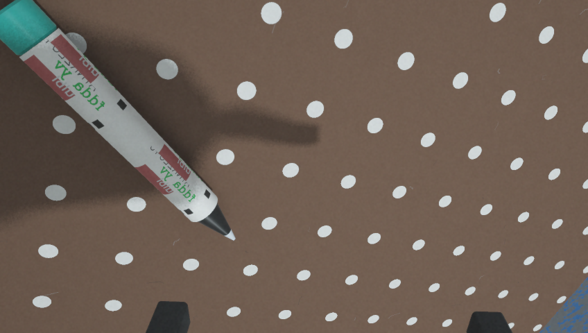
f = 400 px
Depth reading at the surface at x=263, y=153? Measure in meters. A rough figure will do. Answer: 0.21 m
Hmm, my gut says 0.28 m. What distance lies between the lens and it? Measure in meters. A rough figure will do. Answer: 0.21 m
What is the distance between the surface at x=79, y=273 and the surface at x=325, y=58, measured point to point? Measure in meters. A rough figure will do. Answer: 0.17 m
